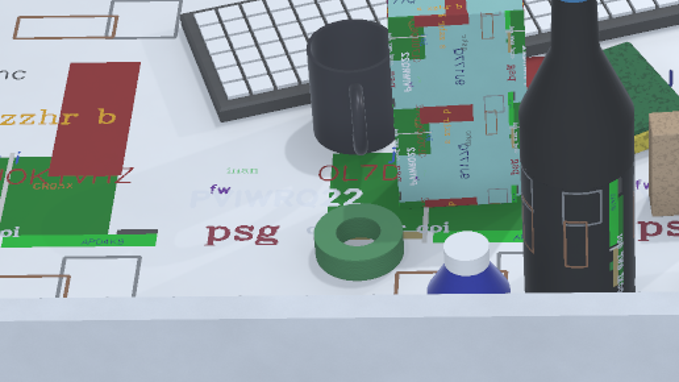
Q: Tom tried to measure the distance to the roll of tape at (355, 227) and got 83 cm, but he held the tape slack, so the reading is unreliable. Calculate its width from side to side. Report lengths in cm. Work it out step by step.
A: Depth: about 229.2 cm
Edge pixels: (315, 241), (403, 241)
Span in the image = 403 - 315 = 88 px
Focal length: about 3240 px
Physical span = depth * span in the image / focal length = 229.2 * 88 / 3240 = 6.2 cm
